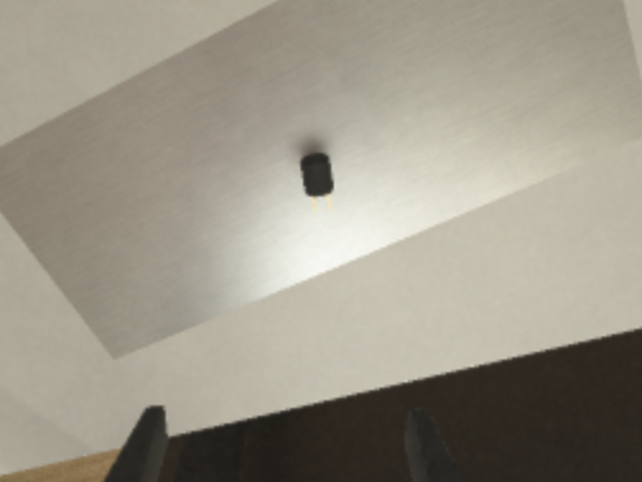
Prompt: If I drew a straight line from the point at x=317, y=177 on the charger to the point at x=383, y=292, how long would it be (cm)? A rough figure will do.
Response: Roughly 14 cm.

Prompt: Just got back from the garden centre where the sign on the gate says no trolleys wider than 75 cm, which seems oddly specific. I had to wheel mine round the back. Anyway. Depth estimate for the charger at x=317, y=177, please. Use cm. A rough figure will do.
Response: Roughly 38 cm.

